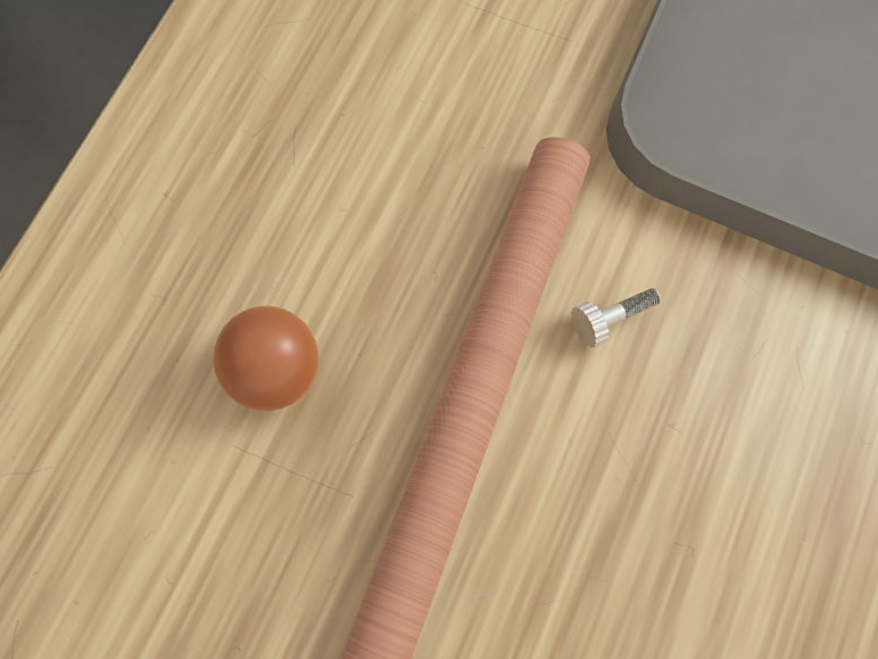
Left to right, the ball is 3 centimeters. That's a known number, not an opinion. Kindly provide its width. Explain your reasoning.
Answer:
Real size ≈ 3.0 cm (from the question)
Answer: 3.0 cm
